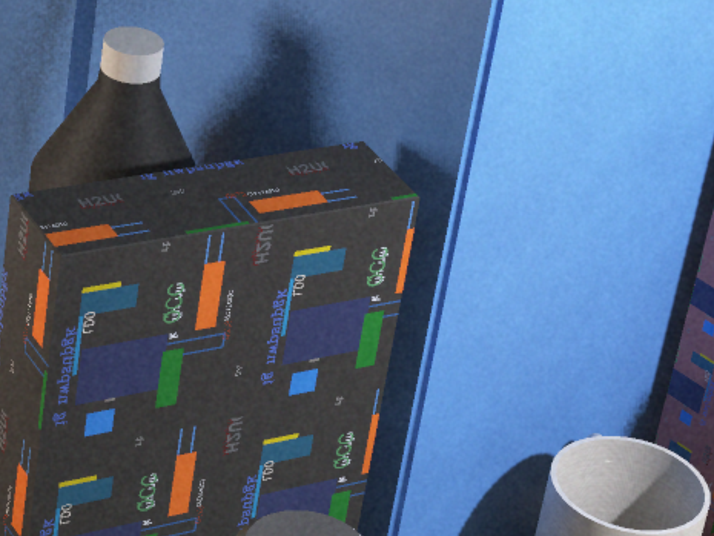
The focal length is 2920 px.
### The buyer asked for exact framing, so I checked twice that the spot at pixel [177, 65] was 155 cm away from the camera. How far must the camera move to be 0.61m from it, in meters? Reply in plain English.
Going by the figure you gave, it's 0.94m.

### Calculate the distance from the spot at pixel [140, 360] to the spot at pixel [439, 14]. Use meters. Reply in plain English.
0.22m

